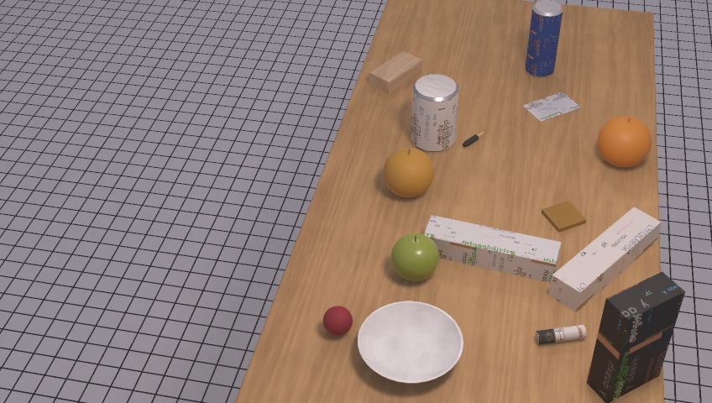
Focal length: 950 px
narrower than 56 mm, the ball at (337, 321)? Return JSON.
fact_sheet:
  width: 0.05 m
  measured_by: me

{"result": true}

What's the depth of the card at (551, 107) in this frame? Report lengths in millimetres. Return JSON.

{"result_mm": 2197}

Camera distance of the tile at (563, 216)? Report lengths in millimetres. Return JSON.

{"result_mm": 1907}

